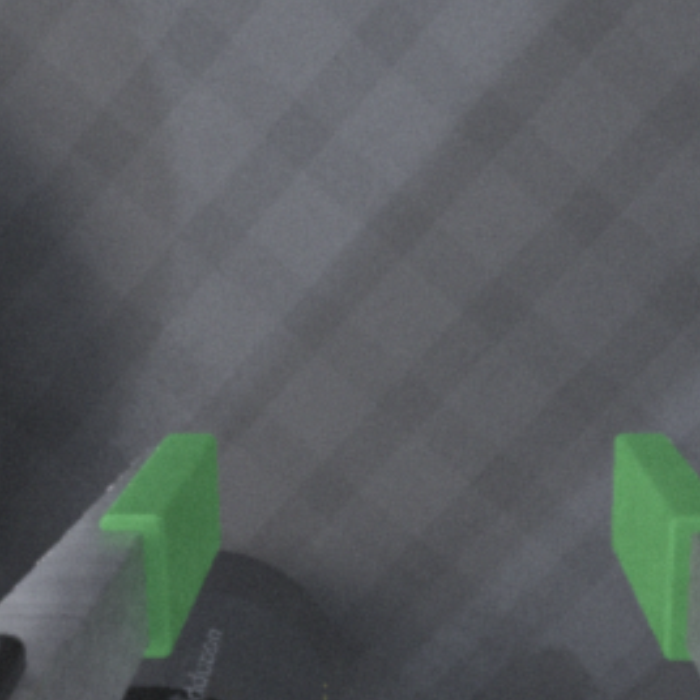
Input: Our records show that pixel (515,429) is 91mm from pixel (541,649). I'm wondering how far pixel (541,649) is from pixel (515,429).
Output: 91mm
